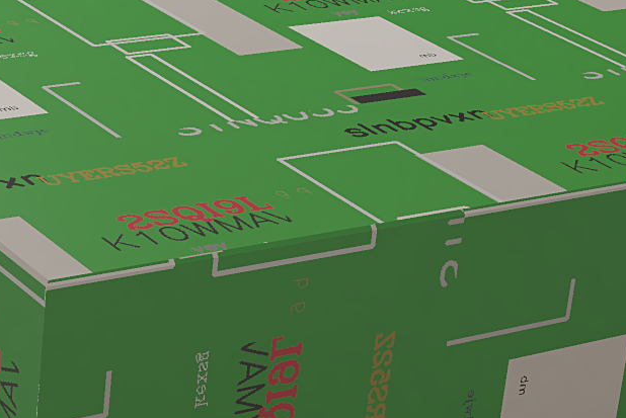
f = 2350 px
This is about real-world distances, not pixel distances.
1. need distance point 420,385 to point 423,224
approximately 1.3 inches
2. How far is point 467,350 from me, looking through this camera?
approximately 17.8 inches
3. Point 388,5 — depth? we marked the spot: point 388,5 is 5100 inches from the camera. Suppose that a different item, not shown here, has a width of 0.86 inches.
It looks closer to 21.8 inches, so I'd double-check that 5100 inches.
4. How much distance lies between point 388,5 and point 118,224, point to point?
approximately 6.2 inches
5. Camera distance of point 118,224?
approximately 16.3 inches
